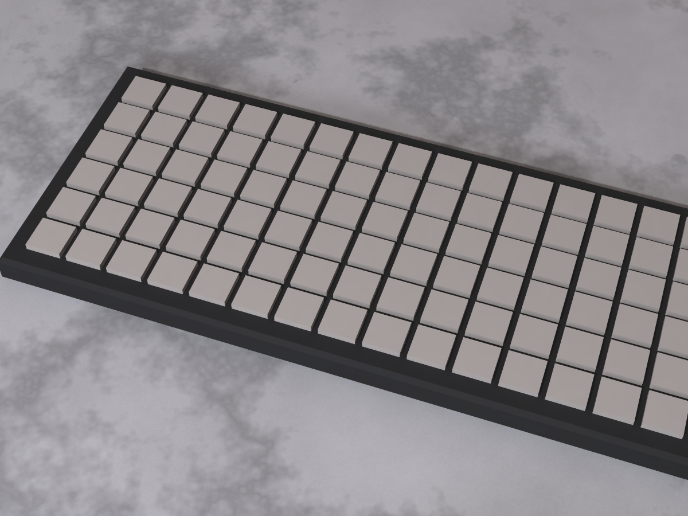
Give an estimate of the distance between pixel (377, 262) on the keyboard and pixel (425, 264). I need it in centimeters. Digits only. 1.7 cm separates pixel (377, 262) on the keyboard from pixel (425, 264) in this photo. 1.7
